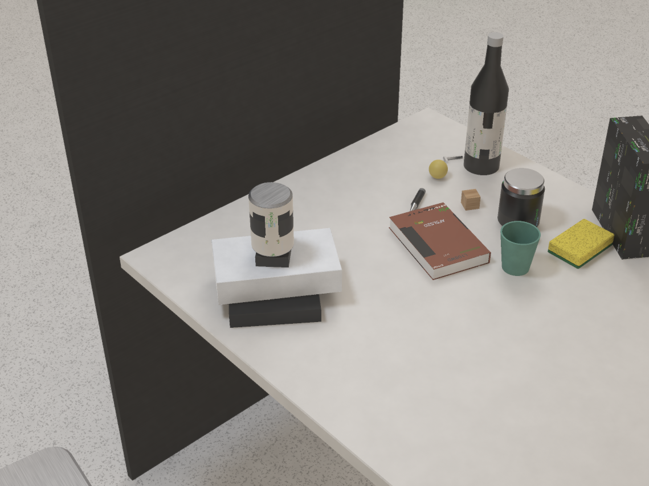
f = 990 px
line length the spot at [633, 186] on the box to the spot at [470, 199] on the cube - 0.33 meters
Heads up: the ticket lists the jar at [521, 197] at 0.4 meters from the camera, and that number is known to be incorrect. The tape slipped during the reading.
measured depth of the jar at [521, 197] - 1.87 meters
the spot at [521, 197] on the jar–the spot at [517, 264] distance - 0.15 meters
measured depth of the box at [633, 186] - 1.77 meters
